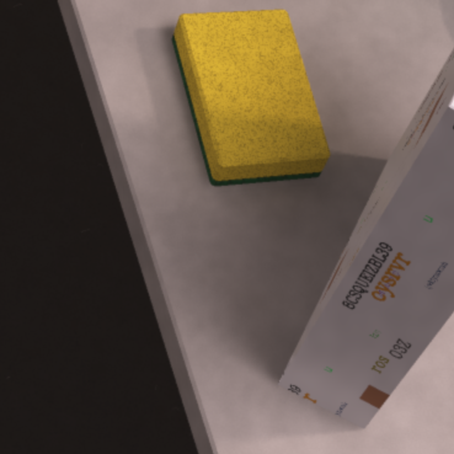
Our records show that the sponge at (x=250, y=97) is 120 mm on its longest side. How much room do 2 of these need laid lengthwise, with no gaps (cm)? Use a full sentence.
That comes to 24 cm.
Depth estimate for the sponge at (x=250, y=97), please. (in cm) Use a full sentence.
Measured from the camera, the sponge at (x=250, y=97) is 107 cm away.
